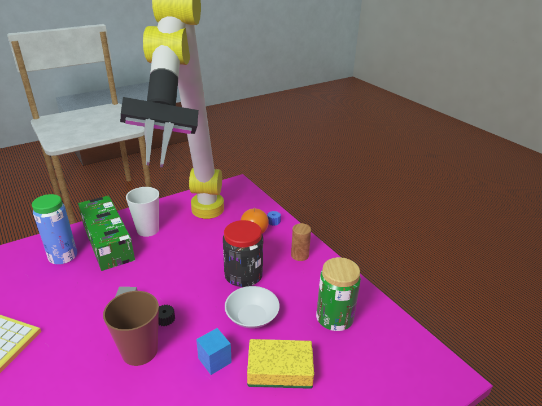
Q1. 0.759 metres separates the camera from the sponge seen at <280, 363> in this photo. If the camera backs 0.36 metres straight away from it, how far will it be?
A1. 1.119 metres

